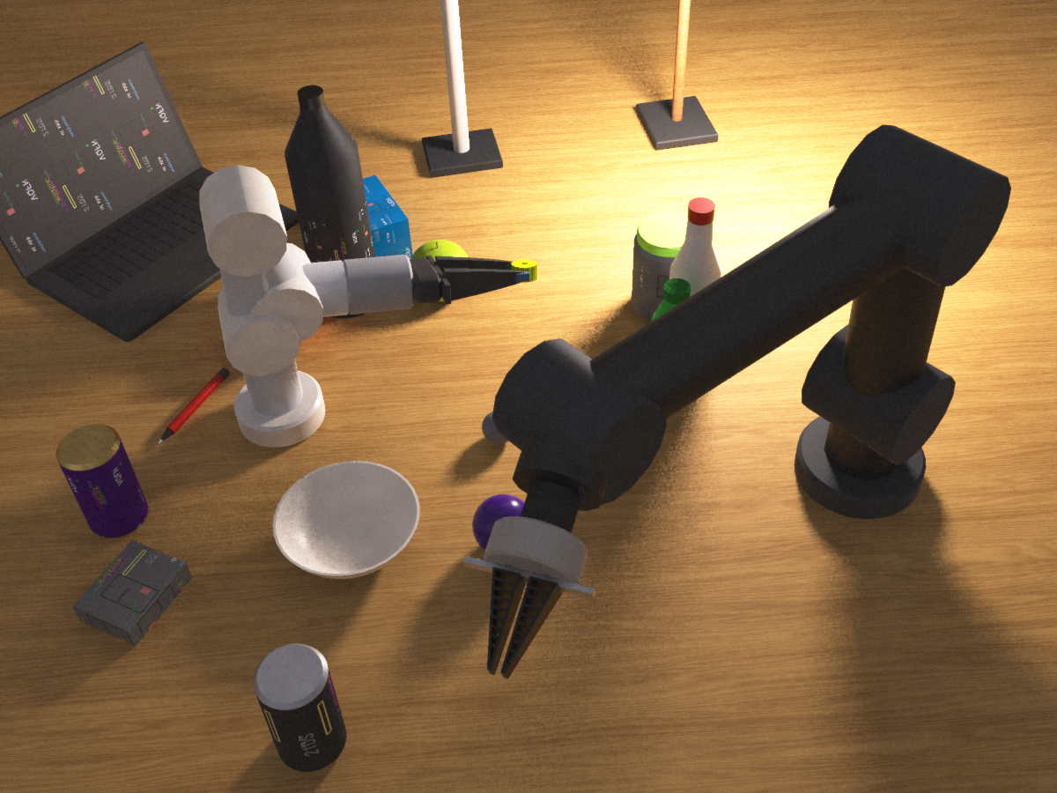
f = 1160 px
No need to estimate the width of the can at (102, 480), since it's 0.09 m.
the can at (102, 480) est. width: 0.09 m.
